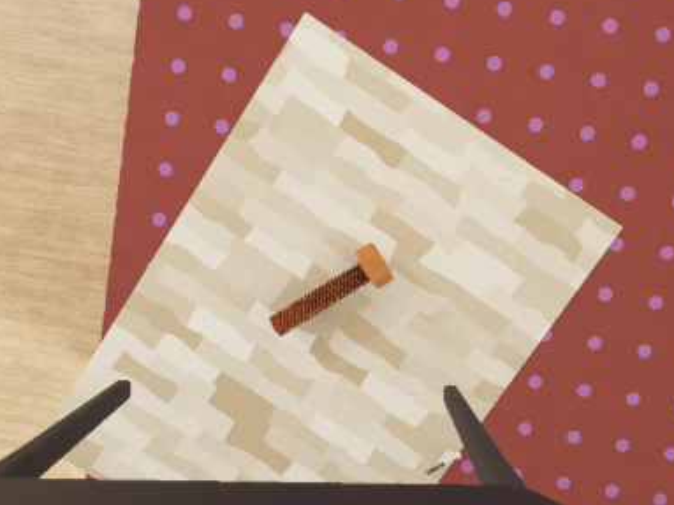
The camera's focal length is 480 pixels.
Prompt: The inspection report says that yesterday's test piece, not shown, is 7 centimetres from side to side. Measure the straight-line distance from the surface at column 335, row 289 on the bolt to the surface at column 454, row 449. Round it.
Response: 14 centimetres

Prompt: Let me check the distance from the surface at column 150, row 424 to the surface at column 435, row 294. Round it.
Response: 22 centimetres

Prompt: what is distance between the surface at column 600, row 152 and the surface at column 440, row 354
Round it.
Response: 17 centimetres

